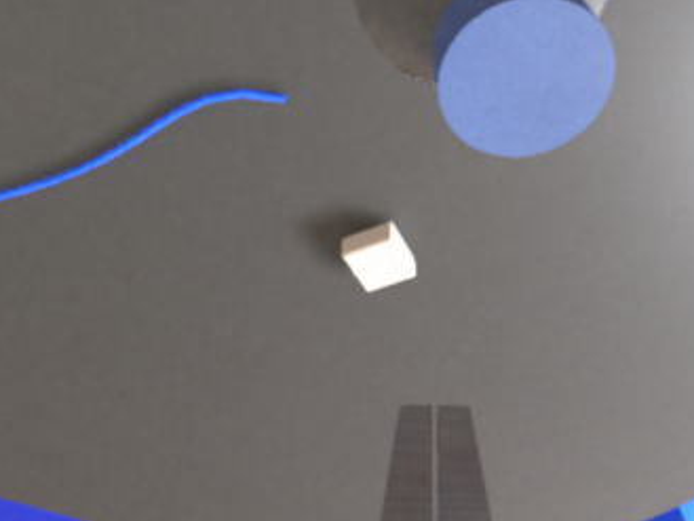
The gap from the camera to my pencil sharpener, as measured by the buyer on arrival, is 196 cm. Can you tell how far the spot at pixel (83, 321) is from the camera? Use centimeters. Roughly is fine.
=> 41 cm
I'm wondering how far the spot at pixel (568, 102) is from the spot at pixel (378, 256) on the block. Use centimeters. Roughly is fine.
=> 24 cm
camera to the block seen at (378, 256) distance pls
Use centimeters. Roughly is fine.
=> 34 cm
